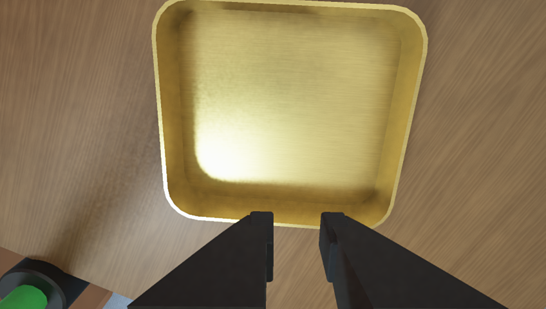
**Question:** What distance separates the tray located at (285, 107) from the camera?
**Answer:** Estimated at 28.9 centimeters.

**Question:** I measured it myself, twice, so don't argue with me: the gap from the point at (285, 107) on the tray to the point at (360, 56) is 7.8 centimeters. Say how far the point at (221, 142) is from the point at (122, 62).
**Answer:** Straight line: 11.6 centimeters.

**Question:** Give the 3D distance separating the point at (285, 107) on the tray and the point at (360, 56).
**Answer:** Using the given value, 7.8 centimeters.

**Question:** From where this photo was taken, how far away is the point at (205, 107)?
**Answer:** The depth is 26.9 centimeters.

